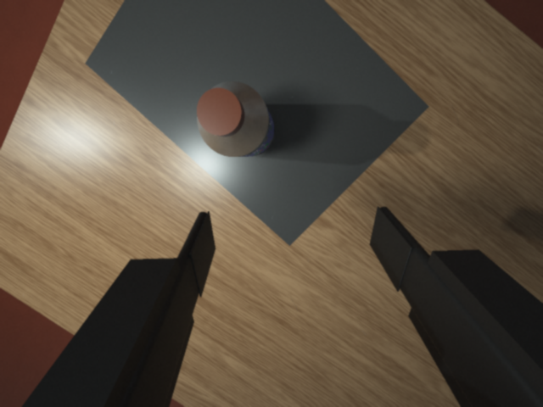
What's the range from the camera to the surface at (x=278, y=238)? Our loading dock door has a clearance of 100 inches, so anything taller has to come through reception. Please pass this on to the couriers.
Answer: About 12.2 inches.
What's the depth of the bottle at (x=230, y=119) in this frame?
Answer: It's about 6.3 inches away.
